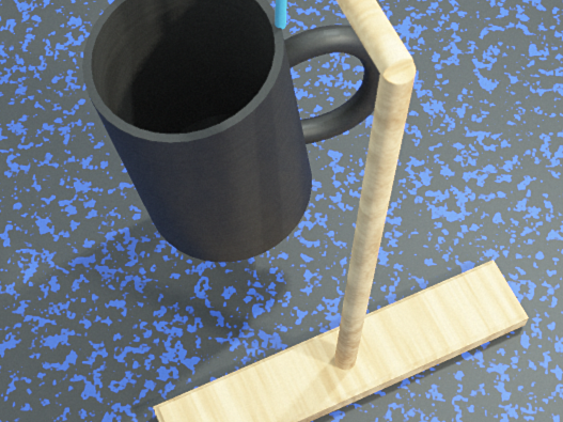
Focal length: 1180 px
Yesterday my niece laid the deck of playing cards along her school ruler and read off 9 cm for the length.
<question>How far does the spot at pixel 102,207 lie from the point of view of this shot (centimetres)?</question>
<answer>54</answer>
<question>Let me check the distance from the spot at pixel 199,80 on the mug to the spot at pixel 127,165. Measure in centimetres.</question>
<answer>6</answer>
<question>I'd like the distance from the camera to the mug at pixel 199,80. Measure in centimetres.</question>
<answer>47</answer>
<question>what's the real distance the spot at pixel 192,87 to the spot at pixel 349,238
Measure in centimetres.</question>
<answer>11</answer>
